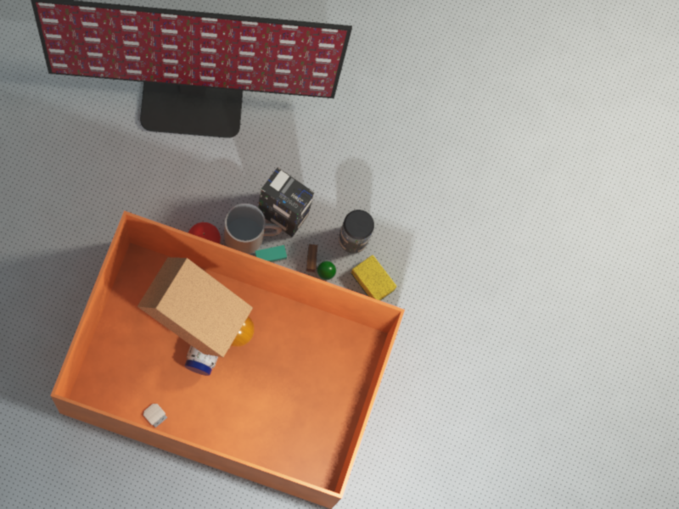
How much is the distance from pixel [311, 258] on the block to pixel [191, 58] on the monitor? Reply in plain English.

0.5 metres or so.

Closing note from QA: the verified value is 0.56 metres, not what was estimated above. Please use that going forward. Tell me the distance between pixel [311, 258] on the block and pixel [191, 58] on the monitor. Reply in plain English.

It's 0.56 metres.

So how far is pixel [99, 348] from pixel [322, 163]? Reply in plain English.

I get 0.71 metres.

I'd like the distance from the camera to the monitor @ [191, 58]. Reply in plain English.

It's 3.52 metres away.

